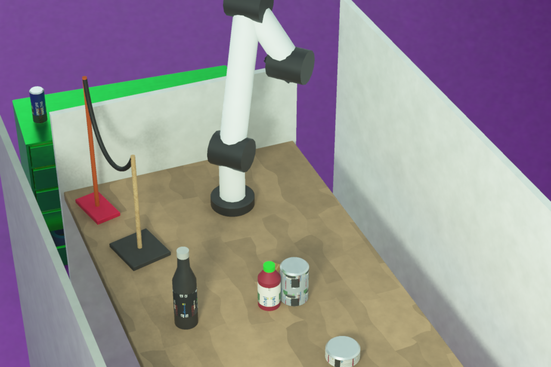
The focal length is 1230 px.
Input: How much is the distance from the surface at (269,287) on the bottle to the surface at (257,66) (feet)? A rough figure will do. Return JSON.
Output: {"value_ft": 9}
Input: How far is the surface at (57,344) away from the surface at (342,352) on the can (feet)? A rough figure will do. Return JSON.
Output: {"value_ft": 2}
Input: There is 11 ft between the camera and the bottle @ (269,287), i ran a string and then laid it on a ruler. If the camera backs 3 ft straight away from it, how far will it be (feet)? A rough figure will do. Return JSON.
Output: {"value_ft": 14}
